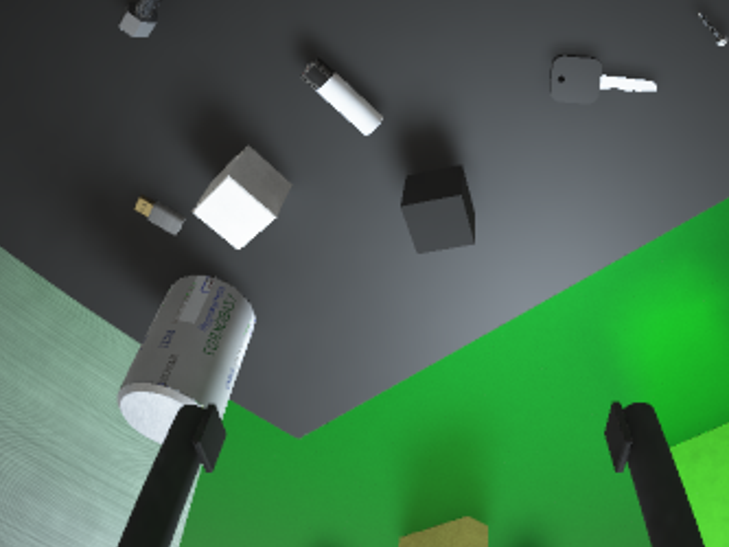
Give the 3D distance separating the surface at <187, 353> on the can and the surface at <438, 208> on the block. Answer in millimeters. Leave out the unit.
185
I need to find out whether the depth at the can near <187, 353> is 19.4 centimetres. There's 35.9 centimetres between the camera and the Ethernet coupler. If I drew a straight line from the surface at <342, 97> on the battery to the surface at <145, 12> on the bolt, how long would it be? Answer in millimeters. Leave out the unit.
122
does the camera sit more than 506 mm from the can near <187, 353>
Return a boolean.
False
